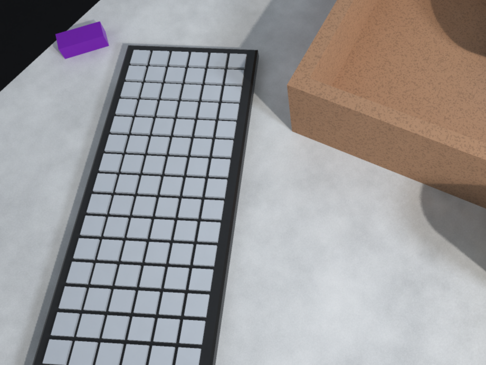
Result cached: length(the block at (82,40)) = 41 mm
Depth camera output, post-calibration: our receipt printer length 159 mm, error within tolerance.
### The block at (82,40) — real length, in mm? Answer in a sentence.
The true length of the block at (82,40), not its pixel size, is 41 mm.

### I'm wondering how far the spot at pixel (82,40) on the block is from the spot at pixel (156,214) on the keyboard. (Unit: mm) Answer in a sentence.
Taking depth into account, the spot at pixel (156,214) on the keyboard and the spot at pixel (82,40) on the block are 183 mm apart.

